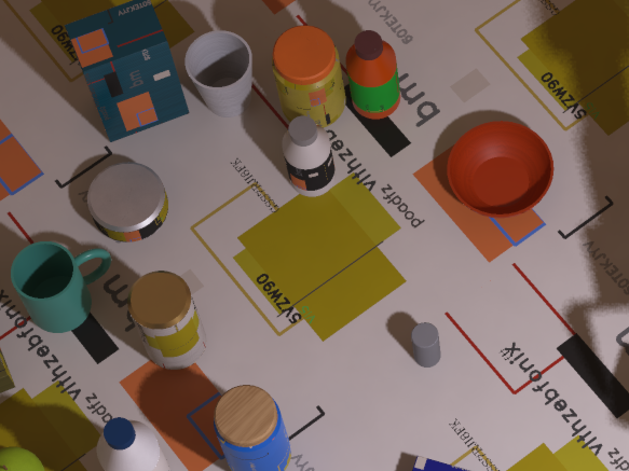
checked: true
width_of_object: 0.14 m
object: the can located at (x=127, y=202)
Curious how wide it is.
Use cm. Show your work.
Real size ≈ 14.0 cm (your figure)
So the width is 14.0 cm.
